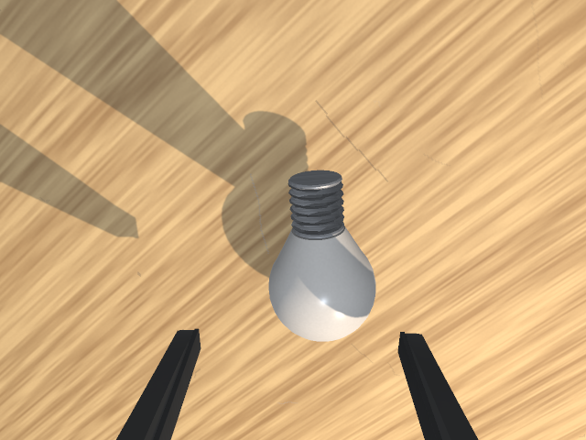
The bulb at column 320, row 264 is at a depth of 12.6 centimetres.
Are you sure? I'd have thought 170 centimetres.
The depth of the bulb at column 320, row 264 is 12.6 centimetres.
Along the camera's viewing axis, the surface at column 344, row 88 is 13.6 centimetres out.
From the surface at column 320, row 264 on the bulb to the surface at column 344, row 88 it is 5.7 centimetres.
